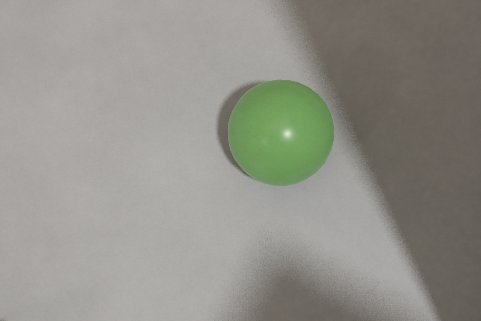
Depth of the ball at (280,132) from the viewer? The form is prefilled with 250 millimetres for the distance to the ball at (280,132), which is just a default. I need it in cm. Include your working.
True size: about 3.8 cm
Opposite edges: (227, 132), (333, 132)
Apparent size = 333 - 227 = 106 px
Focal length: about 690 px
Depth = focal length * true size / apparent size = 690 * 3.8 / 106 = 24.7 cm
